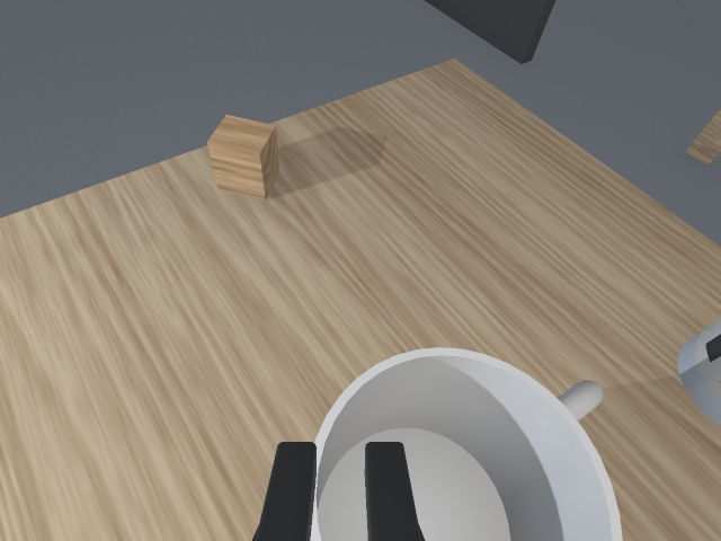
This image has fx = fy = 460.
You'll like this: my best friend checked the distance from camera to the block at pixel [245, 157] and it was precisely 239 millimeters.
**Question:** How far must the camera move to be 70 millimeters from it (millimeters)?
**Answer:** 169 millimeters

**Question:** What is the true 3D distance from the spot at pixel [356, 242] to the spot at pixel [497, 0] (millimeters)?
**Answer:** Approximately 1485 millimeters

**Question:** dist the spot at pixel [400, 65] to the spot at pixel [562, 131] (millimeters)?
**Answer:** Approximately 512 millimeters

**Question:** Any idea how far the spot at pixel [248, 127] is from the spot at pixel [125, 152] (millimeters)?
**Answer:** Approximately 976 millimeters

